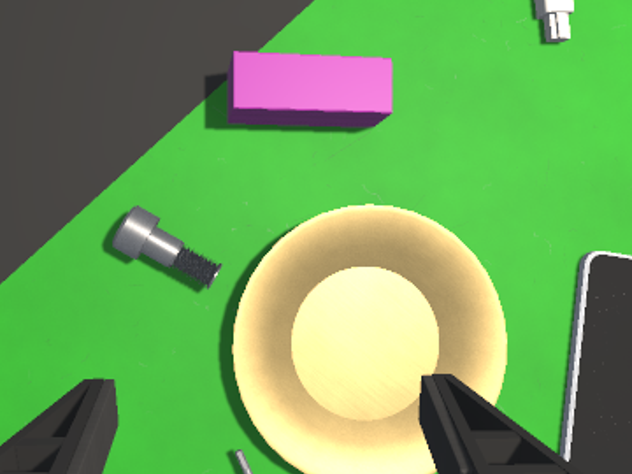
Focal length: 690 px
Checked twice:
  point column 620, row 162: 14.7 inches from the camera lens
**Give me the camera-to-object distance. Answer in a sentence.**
The depth is 14.7 inches.

